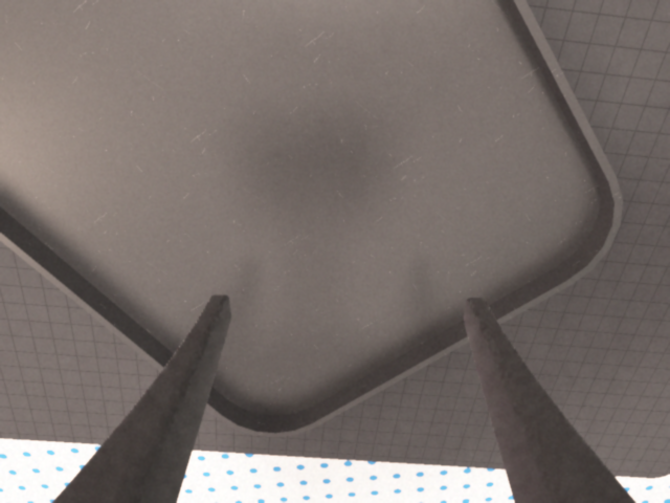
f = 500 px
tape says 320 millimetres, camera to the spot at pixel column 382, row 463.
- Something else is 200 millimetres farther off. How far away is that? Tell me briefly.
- That comes to 520 millimetres.
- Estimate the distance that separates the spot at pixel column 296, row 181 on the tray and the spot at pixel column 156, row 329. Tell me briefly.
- Straight line: 112 millimetres.
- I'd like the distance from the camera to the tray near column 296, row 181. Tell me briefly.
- Depth: 225 millimetres.
